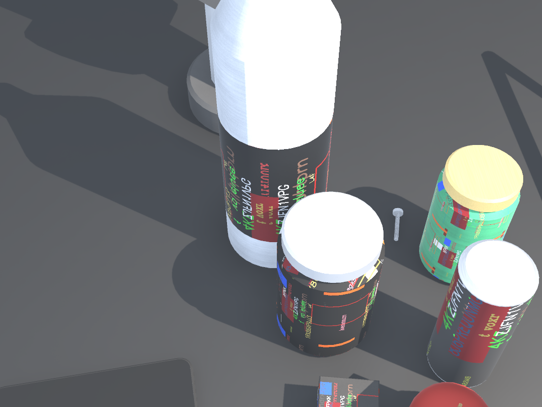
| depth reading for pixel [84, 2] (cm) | 87.7 |
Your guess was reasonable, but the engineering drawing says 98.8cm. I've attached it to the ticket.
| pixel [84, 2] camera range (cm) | 98.8 |
